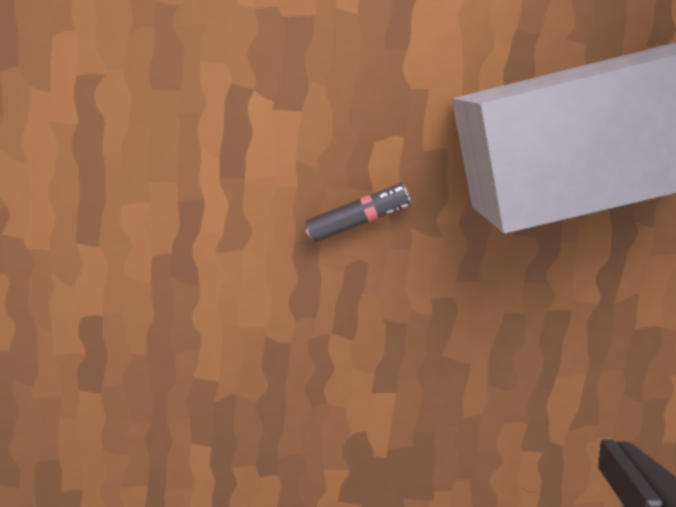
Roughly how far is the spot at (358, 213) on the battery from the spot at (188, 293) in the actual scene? I get 84 millimeters.
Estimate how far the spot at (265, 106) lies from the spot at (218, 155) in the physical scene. About 28 millimeters, straight-line.
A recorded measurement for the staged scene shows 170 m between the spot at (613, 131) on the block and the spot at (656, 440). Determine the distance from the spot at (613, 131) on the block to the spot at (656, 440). About 167 millimeters, going by the photo. Is 170 m a typo?
